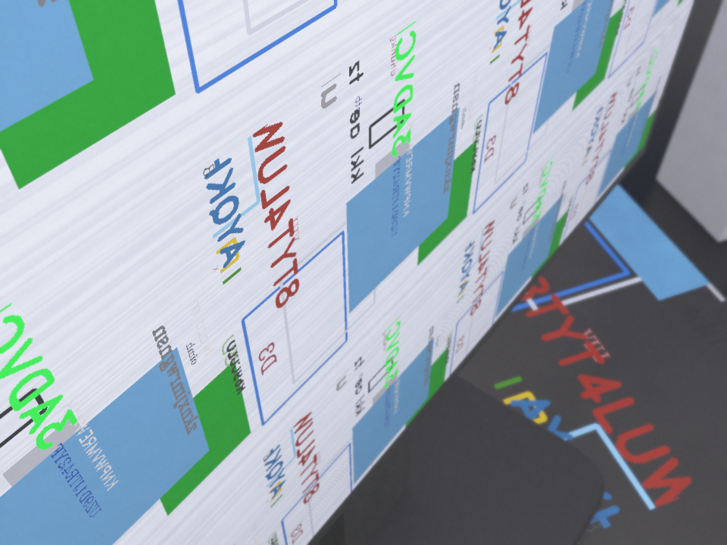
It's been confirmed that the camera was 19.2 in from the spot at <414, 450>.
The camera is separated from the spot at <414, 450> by 19.2 in.
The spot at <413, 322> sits 12 in from the camera.
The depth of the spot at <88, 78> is 4.8 in.
